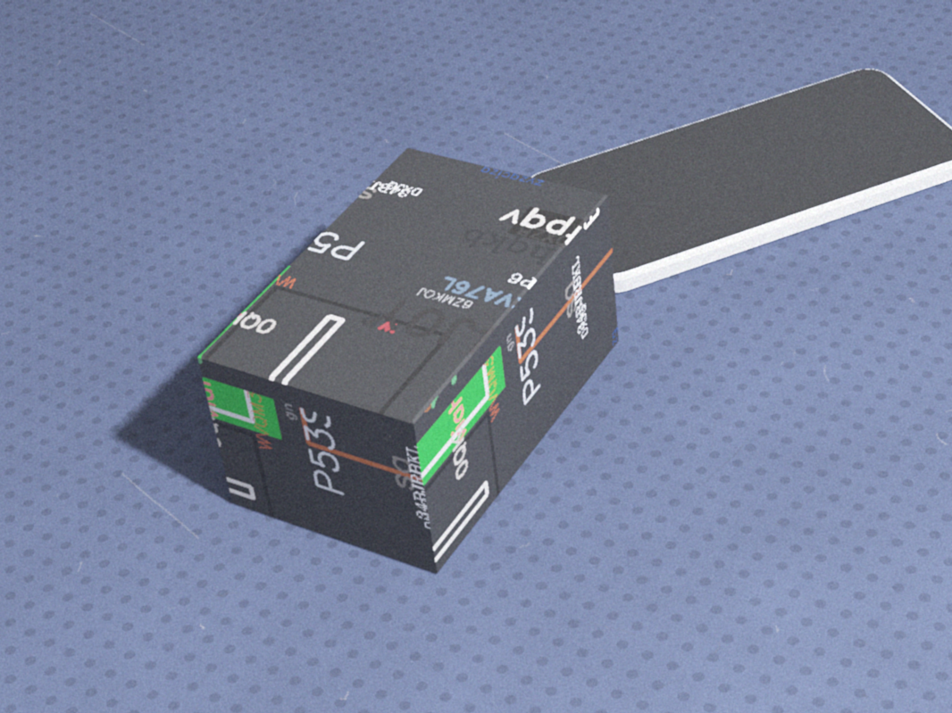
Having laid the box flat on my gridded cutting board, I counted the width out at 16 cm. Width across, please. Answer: 16 cm
